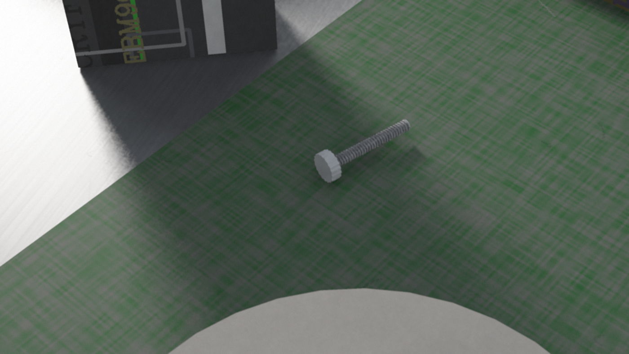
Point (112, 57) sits 35.3 cm from the camera.
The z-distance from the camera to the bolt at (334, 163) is 31 cm.
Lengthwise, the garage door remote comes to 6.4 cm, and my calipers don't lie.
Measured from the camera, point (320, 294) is 22.7 cm away.
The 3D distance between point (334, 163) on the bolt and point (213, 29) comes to 7.2 cm.
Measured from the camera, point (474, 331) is 22 cm away.
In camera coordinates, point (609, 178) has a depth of 31.5 cm.
